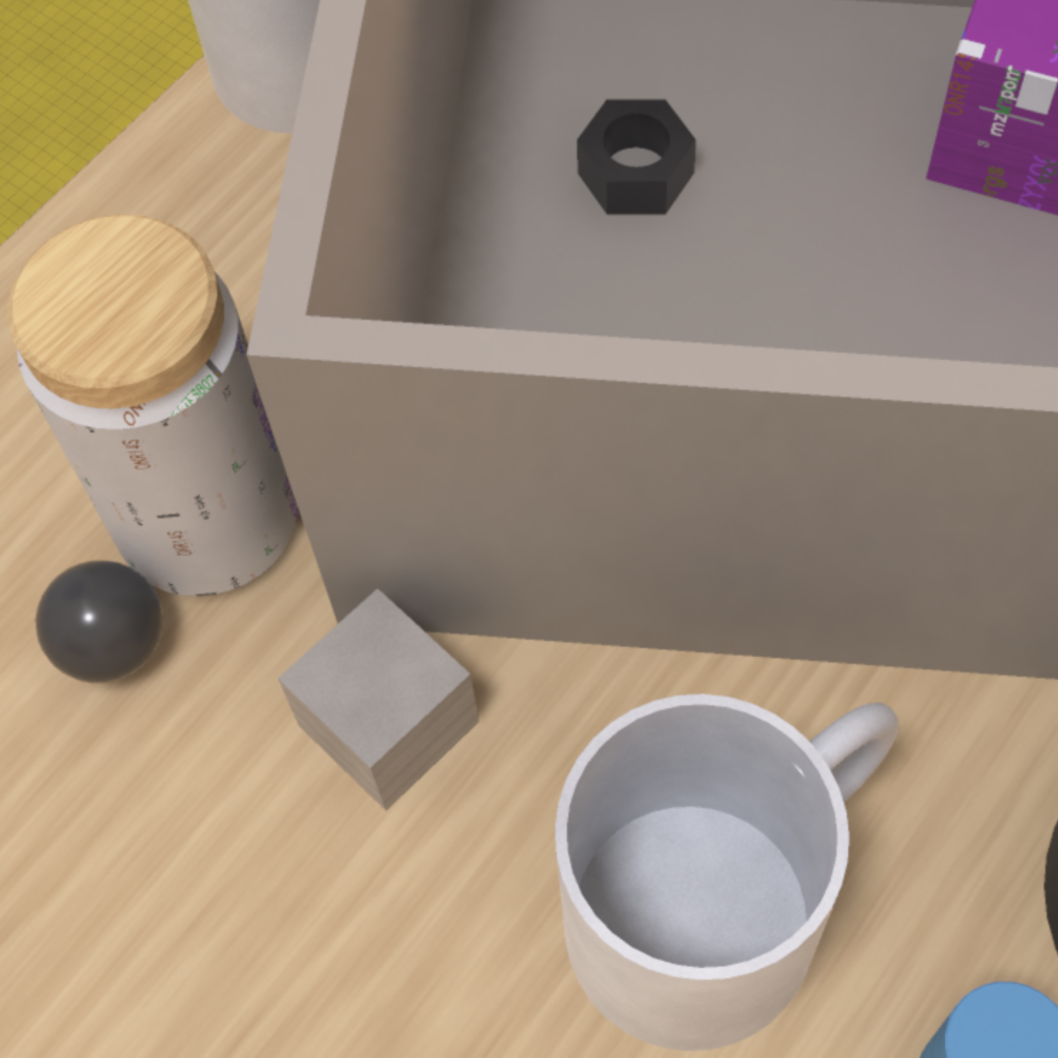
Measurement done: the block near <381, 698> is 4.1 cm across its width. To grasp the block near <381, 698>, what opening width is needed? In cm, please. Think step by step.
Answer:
Actual span = 4.1 cm (from the question)
There's nothing to calculate: the width is 4.1 cm.
